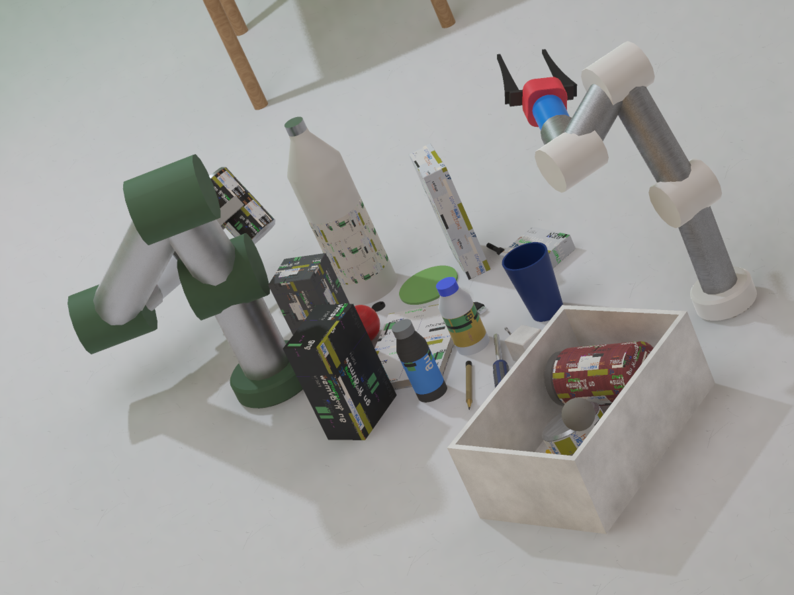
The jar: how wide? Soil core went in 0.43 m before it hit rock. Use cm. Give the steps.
Depth ≈ 310.4 cm
Edges: (597, 345), (602, 405)
Size in the image = √((602 - 597)² + (405 - 345)²) = 60 px
Focal length ≈ 2380 px
True size = depth × size in the image / focal length = 310.4 × 60 / 2380 = 7.8 cm
